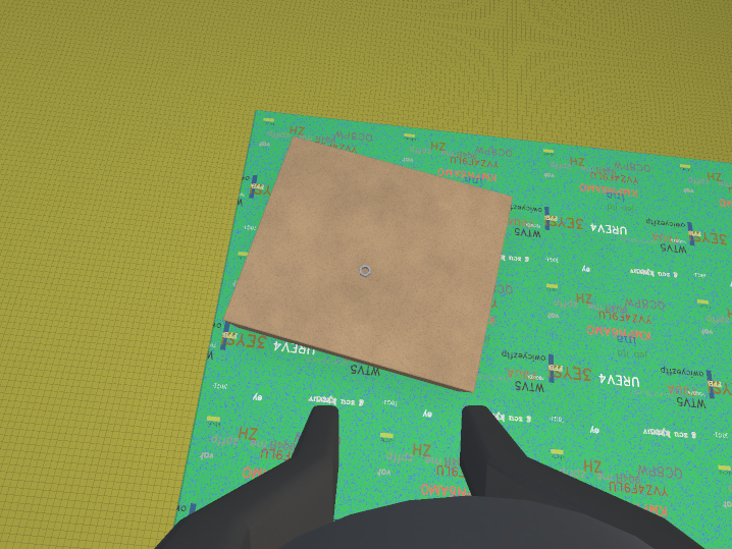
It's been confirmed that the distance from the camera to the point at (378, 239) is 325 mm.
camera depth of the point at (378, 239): 325 mm
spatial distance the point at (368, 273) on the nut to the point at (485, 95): 1055 mm
